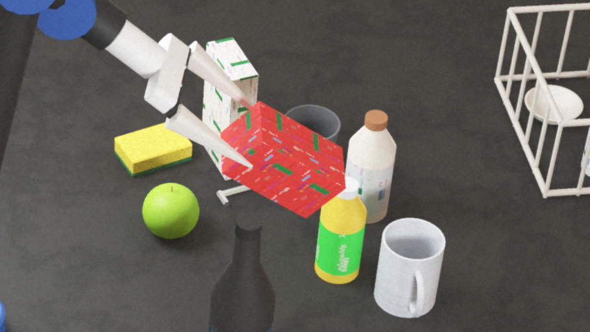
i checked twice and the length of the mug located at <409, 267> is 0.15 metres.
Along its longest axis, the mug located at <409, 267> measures 0.15 metres.
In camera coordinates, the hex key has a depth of 2.96 metres.
